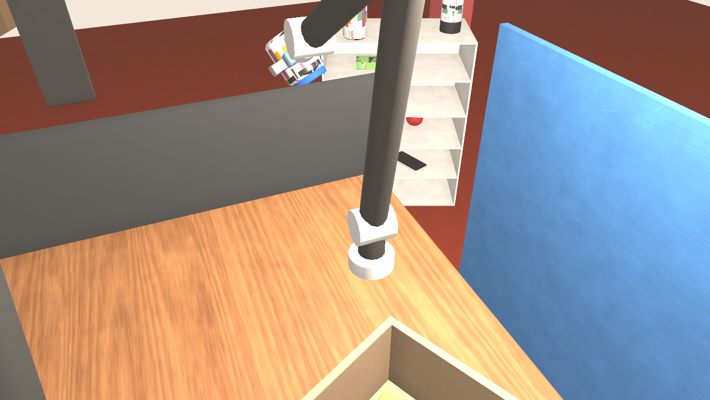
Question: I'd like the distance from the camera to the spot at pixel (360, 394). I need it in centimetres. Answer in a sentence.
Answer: The camera sees the spot at pixel (360, 394) at a depth of 66.5 centimeters.

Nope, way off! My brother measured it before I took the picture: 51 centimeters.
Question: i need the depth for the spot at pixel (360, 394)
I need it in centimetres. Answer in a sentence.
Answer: Relative to the camera, the spot at pixel (360, 394) sits at a depth of 51 centimeters.

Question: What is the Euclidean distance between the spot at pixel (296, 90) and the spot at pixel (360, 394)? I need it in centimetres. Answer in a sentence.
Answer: In the real scene, the spot at pixel (296, 90) and the spot at pixel (360, 394) are separated by 43.3 centimeters, point to point.

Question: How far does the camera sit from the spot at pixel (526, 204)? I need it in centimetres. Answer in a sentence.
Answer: The range from the camera to the spot at pixel (526, 204) is 88.3 centimeters.

